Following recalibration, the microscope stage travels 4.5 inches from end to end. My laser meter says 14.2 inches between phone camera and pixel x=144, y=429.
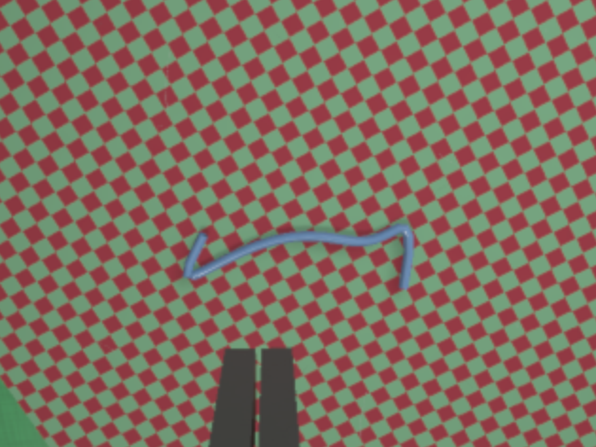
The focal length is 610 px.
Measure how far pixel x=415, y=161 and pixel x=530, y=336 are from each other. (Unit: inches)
4.7 inches
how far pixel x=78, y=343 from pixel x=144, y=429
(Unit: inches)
2.5 inches
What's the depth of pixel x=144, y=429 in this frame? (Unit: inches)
14.2 inches
